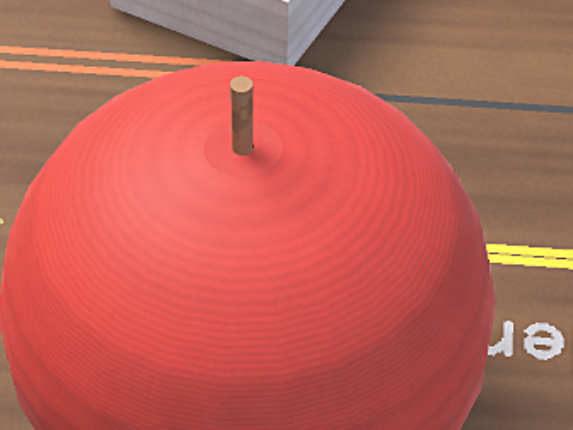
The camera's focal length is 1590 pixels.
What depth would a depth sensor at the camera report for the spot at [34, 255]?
18.6 cm.
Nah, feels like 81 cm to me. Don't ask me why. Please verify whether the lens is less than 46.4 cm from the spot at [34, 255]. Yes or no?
Yes.
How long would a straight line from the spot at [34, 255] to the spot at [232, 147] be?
2.7 cm.
